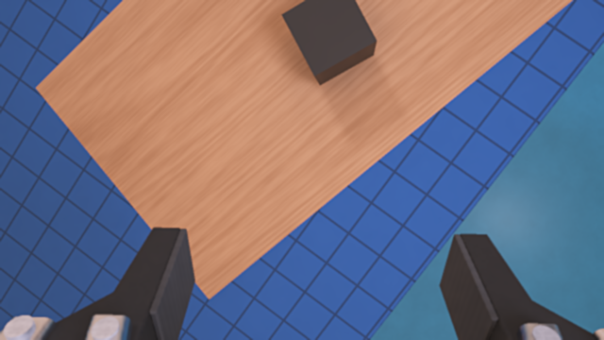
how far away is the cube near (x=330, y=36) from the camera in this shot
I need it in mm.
About 332 millimetres.
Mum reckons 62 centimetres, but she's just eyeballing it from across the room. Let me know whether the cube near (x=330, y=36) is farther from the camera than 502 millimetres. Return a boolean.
False
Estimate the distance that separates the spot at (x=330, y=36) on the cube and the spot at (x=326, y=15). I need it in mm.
About 17 millimetres.
